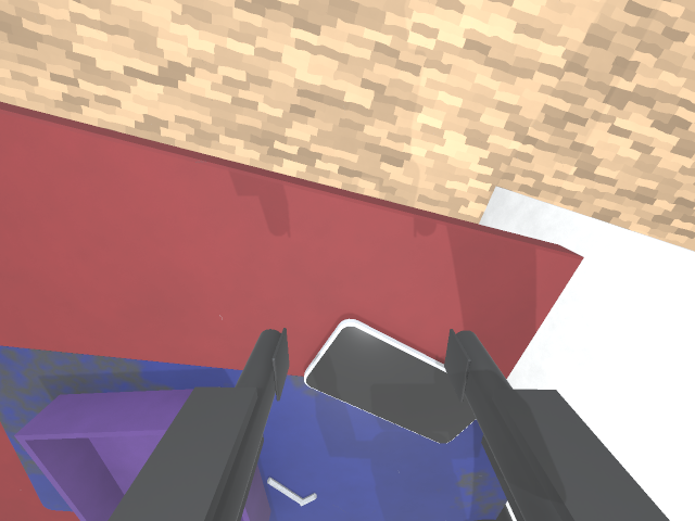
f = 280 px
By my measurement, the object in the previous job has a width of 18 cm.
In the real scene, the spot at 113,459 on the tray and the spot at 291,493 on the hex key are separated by 19 cm, point to point.
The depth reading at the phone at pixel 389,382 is 24 cm.
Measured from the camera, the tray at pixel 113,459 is 29 cm away.
